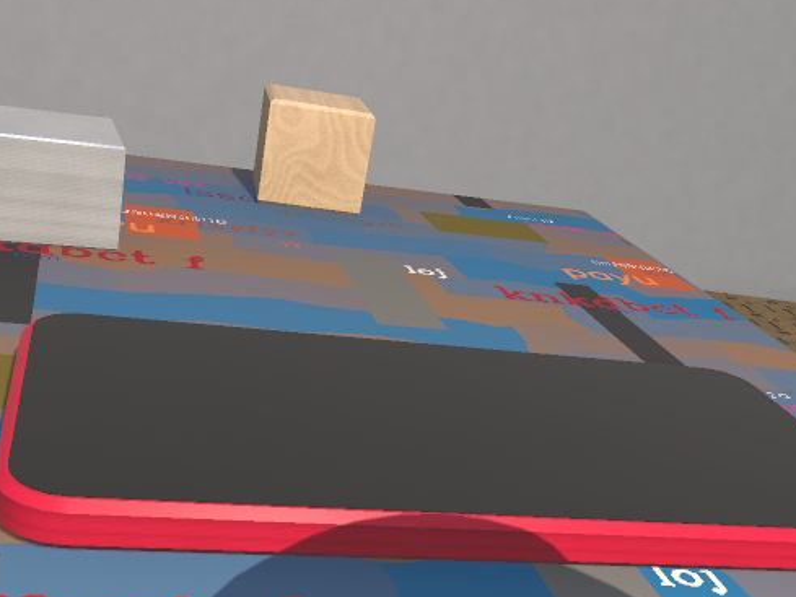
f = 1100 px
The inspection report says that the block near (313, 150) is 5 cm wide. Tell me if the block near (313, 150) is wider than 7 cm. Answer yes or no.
No.

